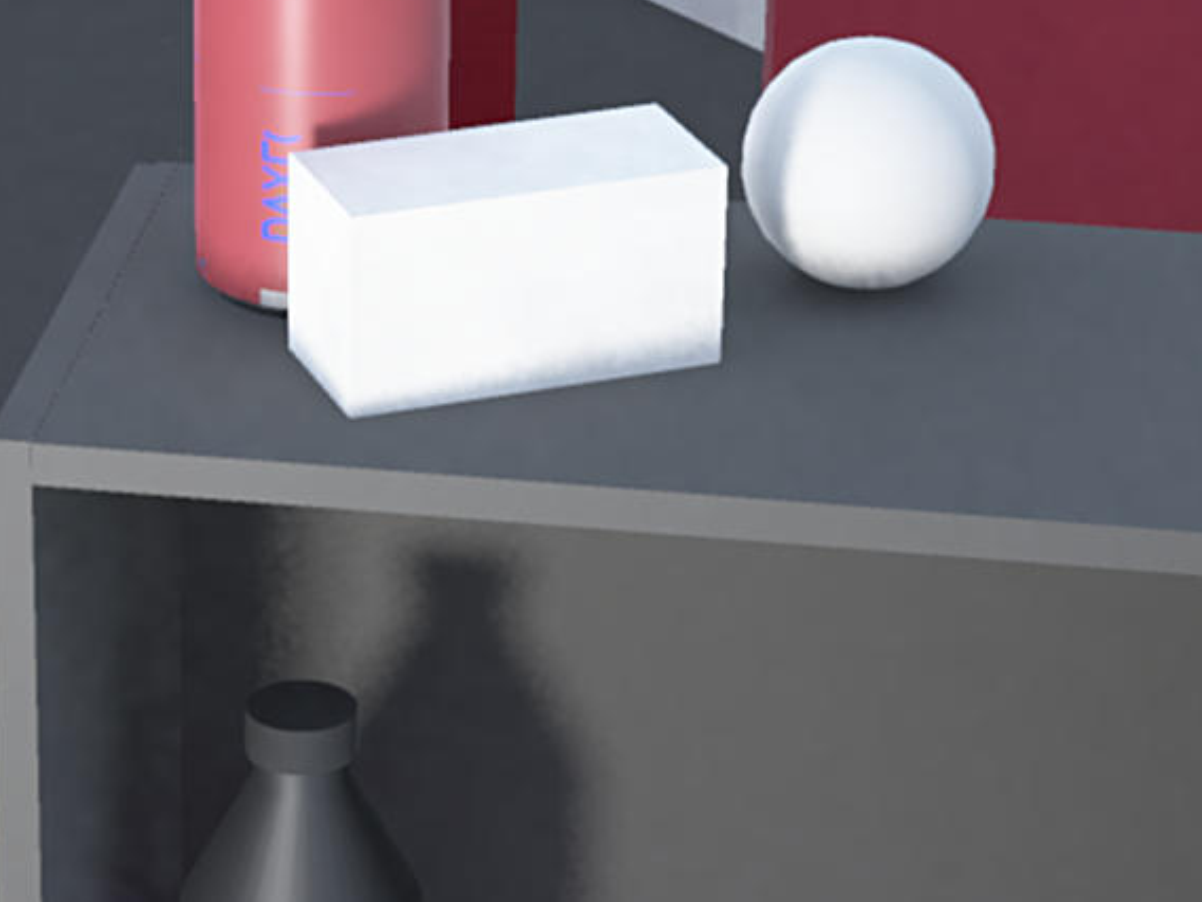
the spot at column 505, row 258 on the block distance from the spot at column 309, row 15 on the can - 0.08 meters
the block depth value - 1.36 meters
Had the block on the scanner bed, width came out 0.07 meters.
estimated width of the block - 0.07 meters
